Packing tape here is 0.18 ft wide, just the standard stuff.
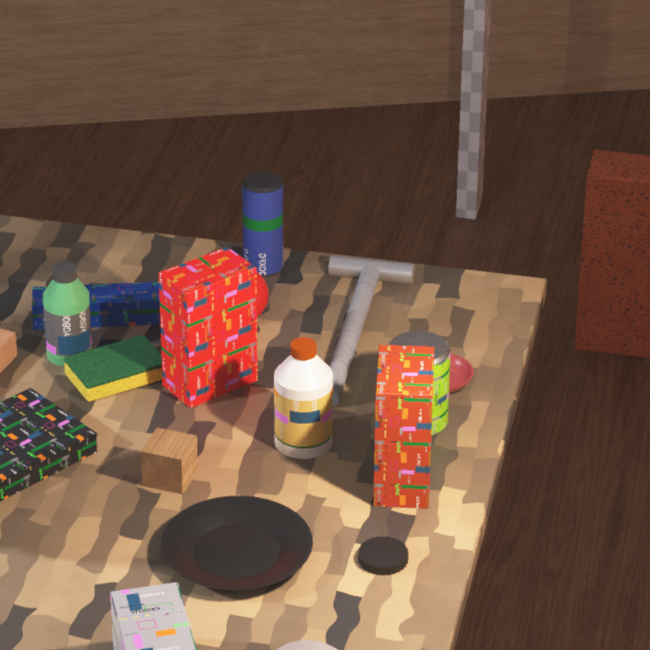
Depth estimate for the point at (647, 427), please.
It's roughly 15 ft from the lens.

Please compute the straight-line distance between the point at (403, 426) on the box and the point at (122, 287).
About 2 ft.

